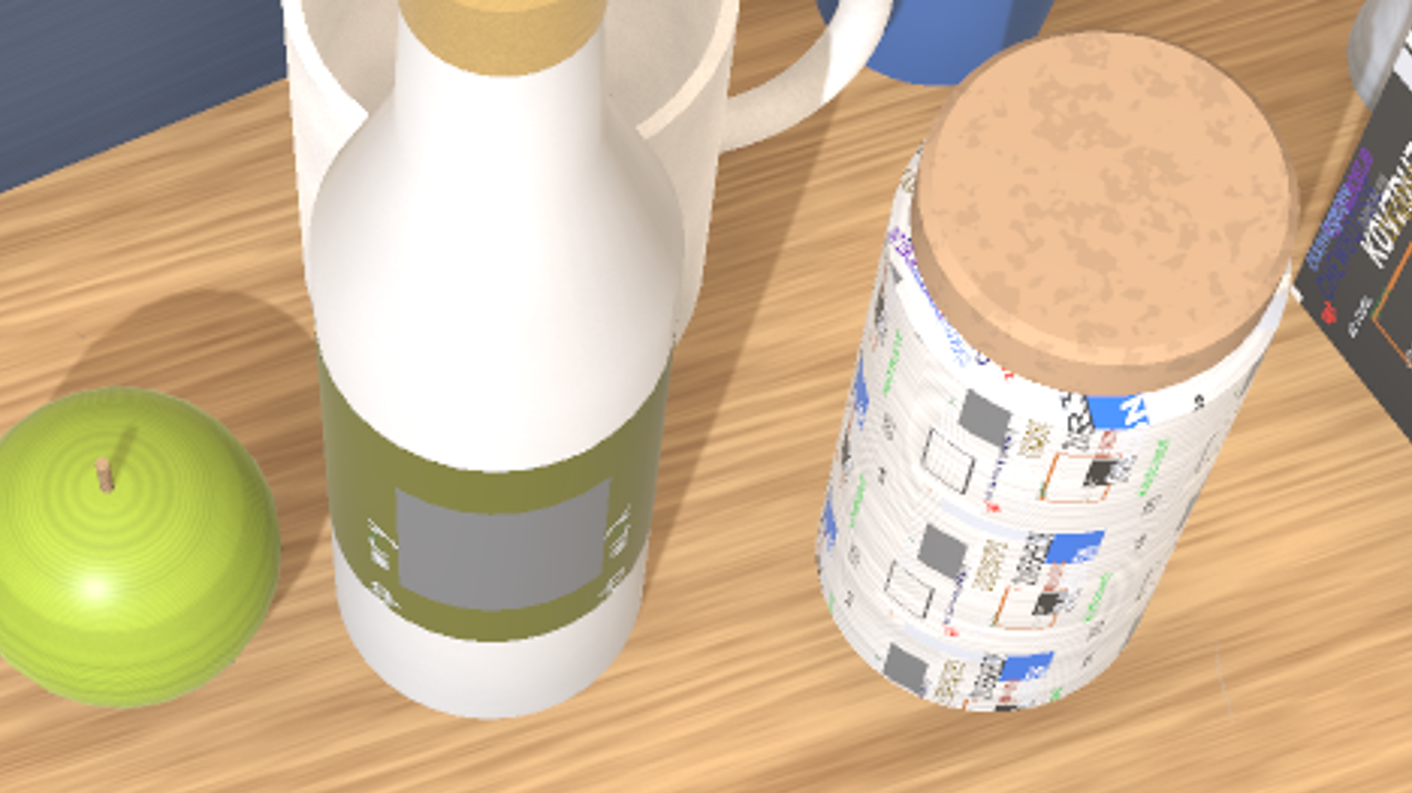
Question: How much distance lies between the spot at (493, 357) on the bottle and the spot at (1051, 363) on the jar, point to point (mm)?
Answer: About 86 millimetres.

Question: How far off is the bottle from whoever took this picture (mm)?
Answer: Approximately 565 millimetres.

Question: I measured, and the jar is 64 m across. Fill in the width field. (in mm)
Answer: Roughly 64 millimetres. The 64 m figure must have the wrong number or unit.

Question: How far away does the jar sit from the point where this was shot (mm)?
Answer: 566 millimetres from the camera.

